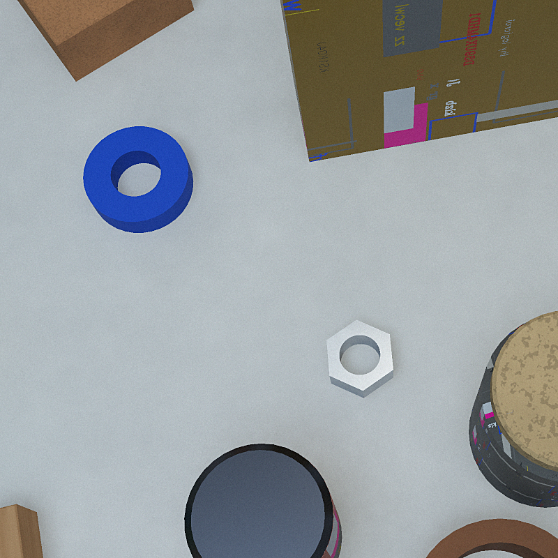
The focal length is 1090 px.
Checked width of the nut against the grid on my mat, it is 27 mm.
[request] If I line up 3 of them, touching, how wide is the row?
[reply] That would be 81 mm.
